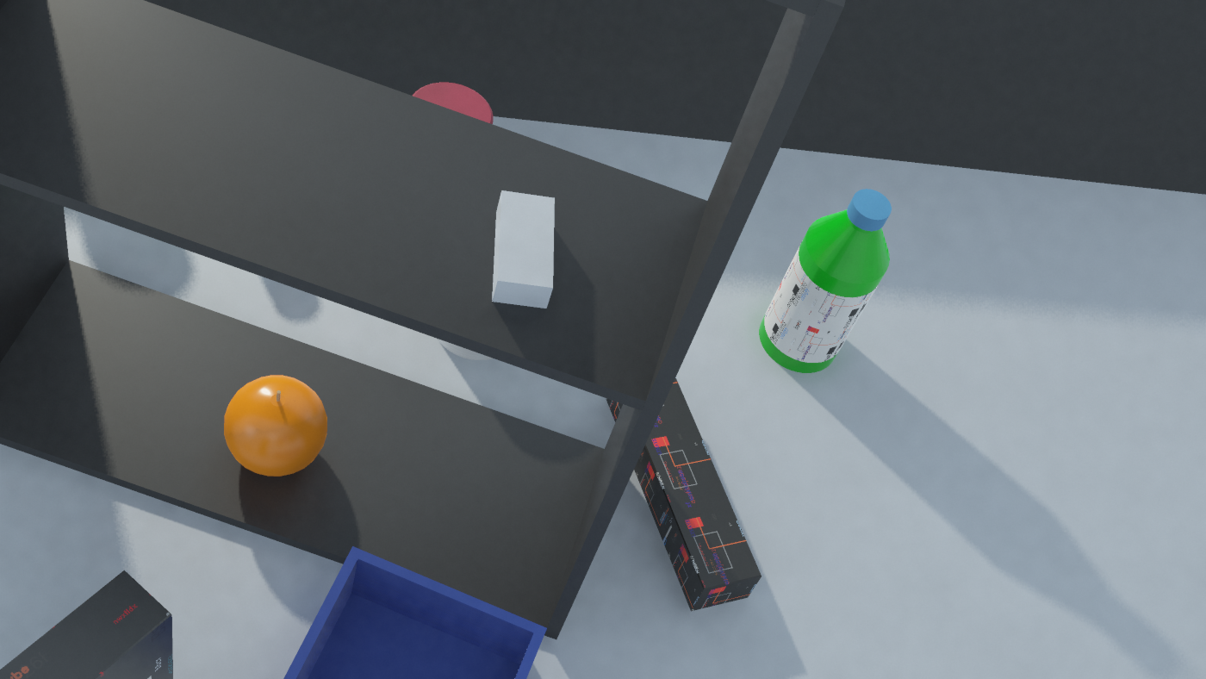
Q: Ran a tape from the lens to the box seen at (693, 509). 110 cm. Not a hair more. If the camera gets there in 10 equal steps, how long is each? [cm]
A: 11 cm
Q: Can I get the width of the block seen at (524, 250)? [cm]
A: About 3.3 cm
